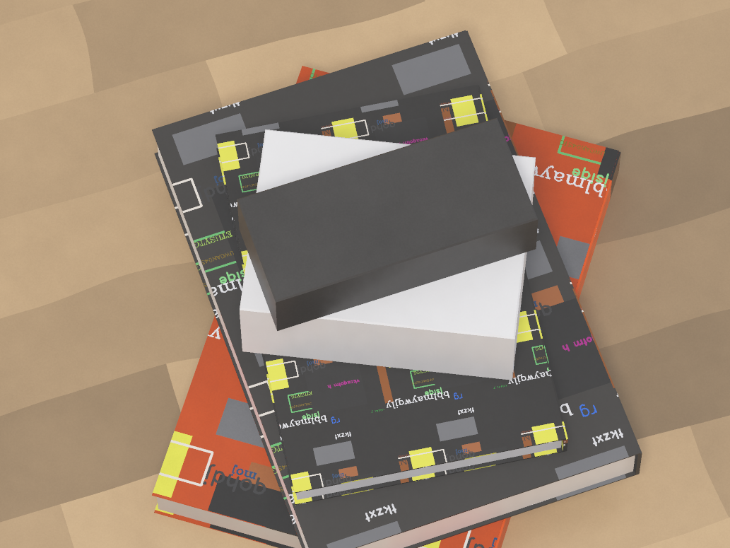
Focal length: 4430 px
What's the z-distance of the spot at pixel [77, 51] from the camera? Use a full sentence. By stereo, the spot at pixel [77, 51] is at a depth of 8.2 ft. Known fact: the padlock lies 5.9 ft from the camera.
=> The depth of the spot at pixel [77, 51] is 8.2 ft.
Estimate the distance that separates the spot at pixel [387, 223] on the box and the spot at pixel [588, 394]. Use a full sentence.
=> Measured point to point, the spot at pixel [387, 223] on the box and the spot at pixel [588, 394] are 0.5 ft apart.
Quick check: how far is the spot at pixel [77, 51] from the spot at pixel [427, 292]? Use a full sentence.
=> The spot at pixel [77, 51] and the spot at pixel [427, 292] are 1 ft apart.
